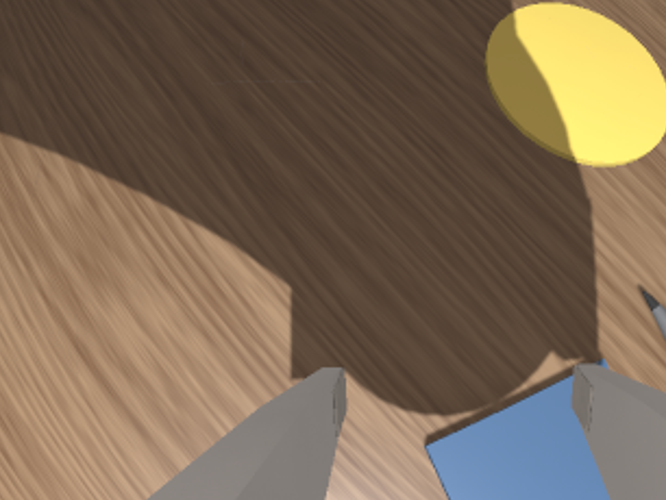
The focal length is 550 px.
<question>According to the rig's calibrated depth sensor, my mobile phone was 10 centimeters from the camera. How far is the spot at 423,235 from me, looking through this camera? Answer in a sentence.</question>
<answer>The camera sees the spot at 423,235 at a depth of 22.2 centimeters.</answer>
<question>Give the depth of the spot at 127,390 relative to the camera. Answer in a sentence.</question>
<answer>The camera is separated from the spot at 127,390 by 20.5 centimeters.</answer>
